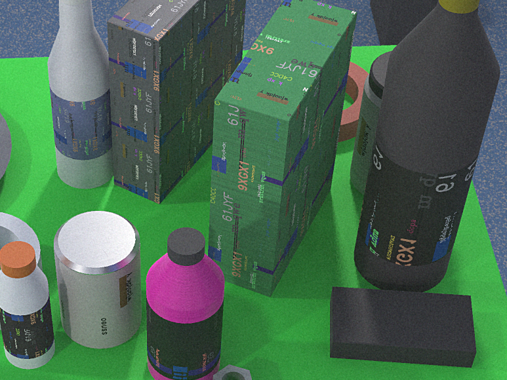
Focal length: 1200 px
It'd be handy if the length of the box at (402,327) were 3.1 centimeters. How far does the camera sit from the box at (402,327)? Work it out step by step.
Real span ~ 12.5 cm
Endpoints: (330, 322), (474, 331)
Apparent span = sqrt((474 - 330)**2 + (331 - 322)**2) = 144 px
Depth = focal length * real span / apparent span = 1200 * 12.5 / 144 = 104.2 cm
